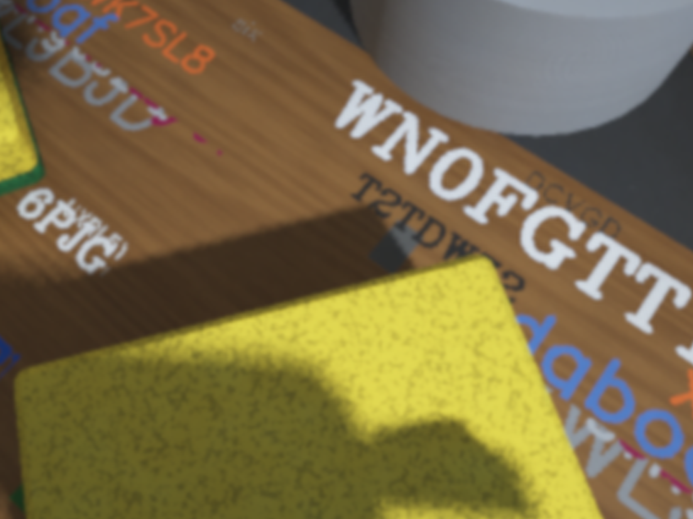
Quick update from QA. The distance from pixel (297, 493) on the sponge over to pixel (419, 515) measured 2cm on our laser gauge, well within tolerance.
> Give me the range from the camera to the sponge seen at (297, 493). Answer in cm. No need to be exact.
11cm
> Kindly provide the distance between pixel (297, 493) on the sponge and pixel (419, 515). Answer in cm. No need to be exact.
2cm
